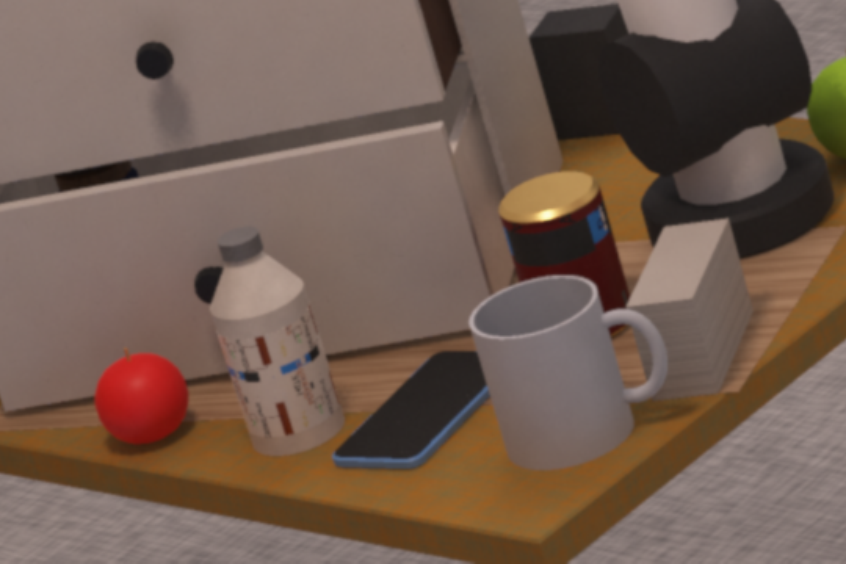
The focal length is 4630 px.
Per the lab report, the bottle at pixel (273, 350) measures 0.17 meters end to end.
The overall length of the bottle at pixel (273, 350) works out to 0.17 meters.
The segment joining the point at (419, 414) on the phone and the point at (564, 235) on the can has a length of 0.17 meters.
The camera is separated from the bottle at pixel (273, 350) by 3.33 meters.
